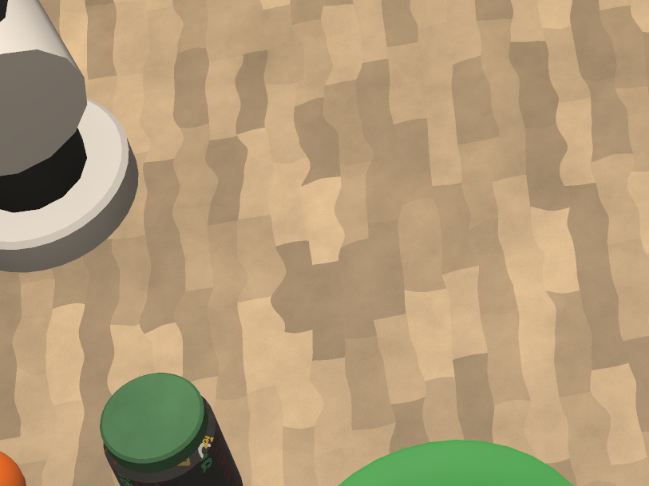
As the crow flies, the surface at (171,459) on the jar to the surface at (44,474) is 0.16 meters.
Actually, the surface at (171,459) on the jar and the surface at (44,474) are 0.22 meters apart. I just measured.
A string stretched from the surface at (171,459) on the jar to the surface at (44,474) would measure 0.22 meters.
